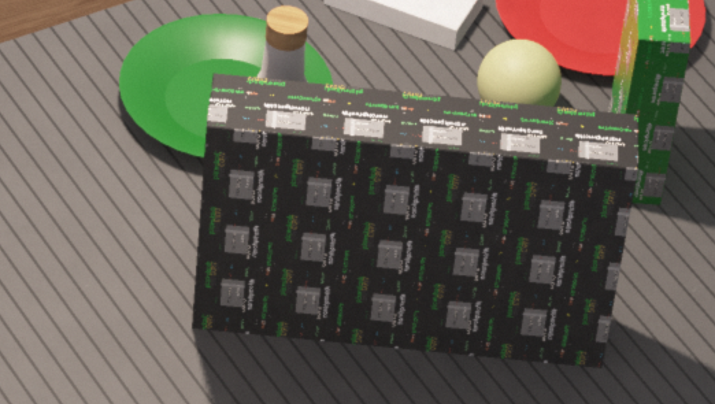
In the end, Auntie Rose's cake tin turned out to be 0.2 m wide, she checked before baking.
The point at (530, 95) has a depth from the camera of 3 m.
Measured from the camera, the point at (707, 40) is 3.1 m away.
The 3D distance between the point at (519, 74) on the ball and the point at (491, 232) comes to 0.3 m.
